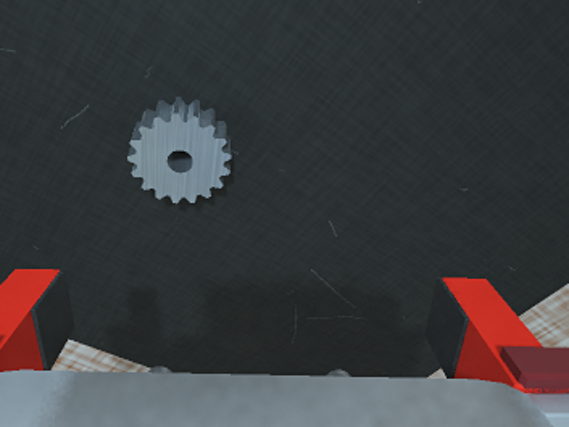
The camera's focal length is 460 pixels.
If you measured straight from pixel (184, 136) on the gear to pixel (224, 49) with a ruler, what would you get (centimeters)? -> 4.2 centimeters.
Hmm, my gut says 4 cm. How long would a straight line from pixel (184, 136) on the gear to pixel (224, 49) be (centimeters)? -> 4.2 centimeters.
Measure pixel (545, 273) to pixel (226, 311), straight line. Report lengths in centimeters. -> 21.4 centimeters.
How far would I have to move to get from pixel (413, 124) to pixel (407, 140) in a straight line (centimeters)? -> 0.9 centimeters.
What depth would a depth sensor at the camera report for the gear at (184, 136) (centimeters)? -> 20.3 centimeters.
